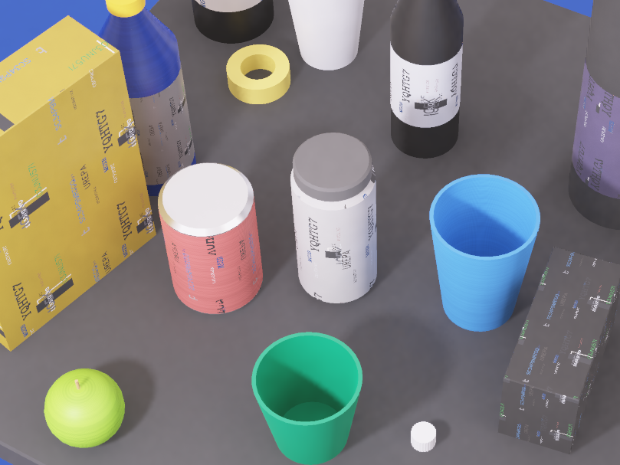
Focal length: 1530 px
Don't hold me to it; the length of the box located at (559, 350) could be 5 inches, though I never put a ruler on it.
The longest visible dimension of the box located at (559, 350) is 6 inches.
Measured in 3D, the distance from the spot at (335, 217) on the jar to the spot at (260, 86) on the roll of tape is 10 inches.
